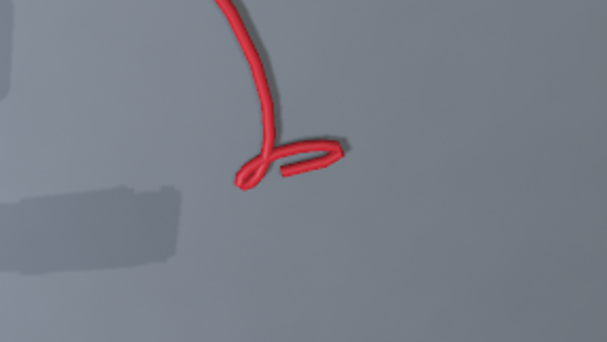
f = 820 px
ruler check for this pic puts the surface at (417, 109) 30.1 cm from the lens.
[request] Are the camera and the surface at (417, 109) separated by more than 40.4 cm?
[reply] No
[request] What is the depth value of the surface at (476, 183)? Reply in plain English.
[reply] It's 32.3 cm away.
